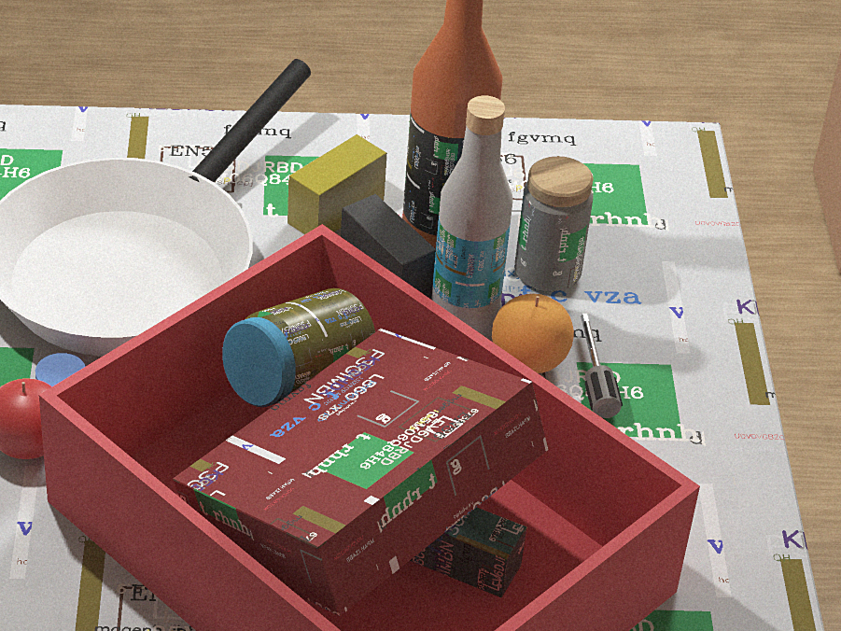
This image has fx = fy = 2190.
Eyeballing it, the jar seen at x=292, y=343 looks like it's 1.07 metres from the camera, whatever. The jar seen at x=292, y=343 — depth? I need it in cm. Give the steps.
Actual size ≈ 12.1 cm
Edge pixels: (229, 382), (352, 294)
Apparent size = √((352 - 229)² + (382 - 294)²) = 151 px
Depth = focal length × actual size / apparent size = 2190 × 12.1 / 151 = 175.5 cm
